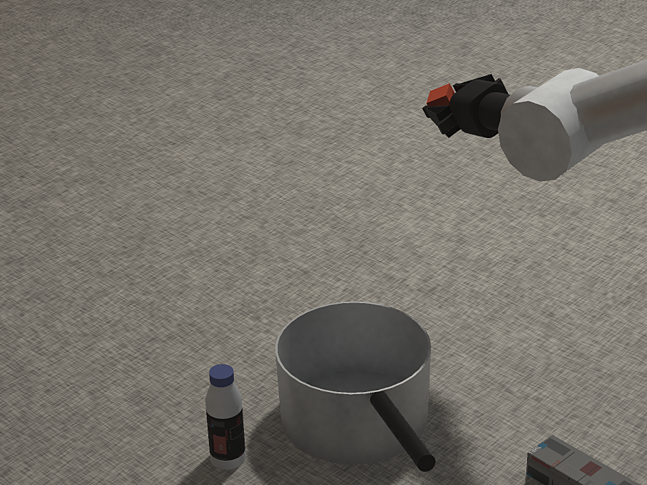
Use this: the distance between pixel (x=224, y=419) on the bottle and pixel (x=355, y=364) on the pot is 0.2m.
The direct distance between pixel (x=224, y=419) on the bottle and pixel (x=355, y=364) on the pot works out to 0.2m.
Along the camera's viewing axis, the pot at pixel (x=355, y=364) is 1.52m out.
